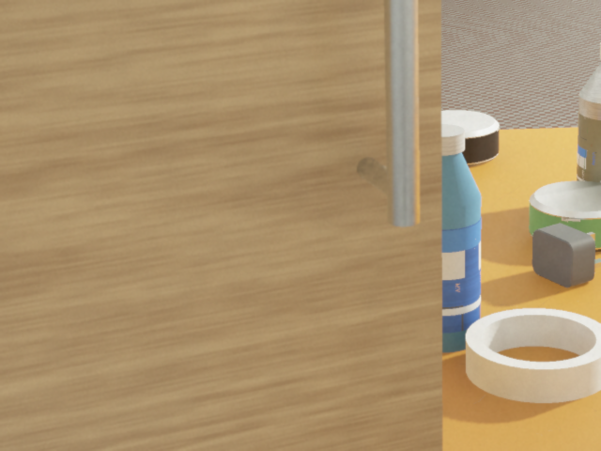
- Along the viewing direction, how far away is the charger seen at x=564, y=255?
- 1.12m.
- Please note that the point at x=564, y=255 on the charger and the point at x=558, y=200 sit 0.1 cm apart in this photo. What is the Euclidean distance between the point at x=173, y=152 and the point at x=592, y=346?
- 0.572m.
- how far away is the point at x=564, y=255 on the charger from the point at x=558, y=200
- That 0.1 cm doesn't fit this picture. I'd estimate 0.1m.
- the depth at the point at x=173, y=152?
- 0.491m.
